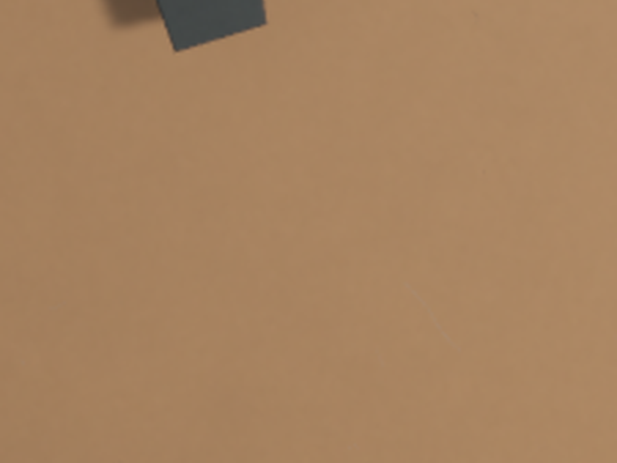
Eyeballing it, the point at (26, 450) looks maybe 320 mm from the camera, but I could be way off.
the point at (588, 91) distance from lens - 397 mm
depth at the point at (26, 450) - 484 mm
